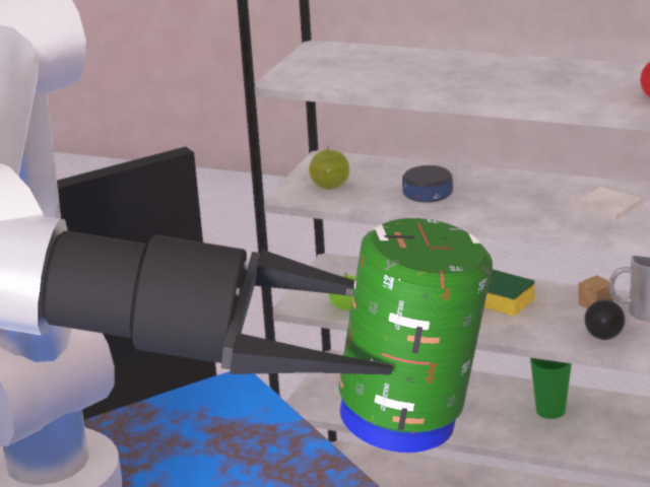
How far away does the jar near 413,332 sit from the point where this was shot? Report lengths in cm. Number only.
89.7
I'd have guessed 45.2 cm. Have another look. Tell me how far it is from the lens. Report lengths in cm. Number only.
89.7
